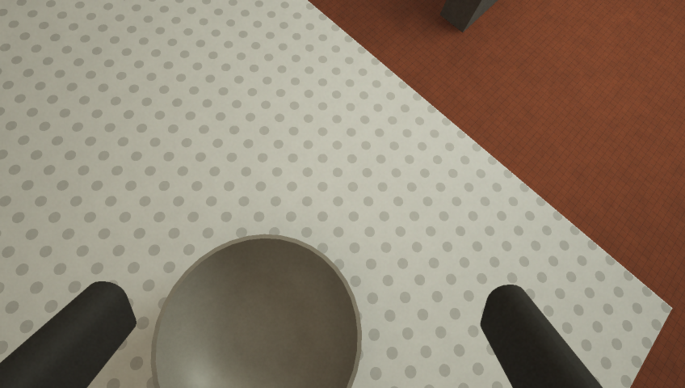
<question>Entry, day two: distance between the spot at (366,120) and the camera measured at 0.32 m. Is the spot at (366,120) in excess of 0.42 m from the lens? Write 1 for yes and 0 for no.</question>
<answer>0</answer>
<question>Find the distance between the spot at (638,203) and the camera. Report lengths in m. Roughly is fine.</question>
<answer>1.23 m</answer>
